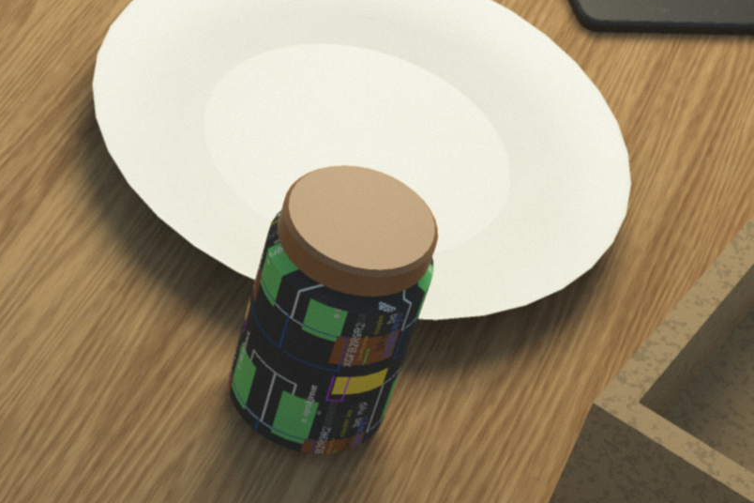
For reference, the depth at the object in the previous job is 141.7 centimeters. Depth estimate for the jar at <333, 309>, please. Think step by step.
True span ≈ 12.3 cm
Endpoints: (286, 446), (378, 170)
Span in the image = √((378 − 286)² + (446 − 170)²) = 291 px
Focal length ≈ 2250 px
Depth = focal length × true span ÷ span in the image = 2250 × 12.3 ÷ 291 = 95.1 cm
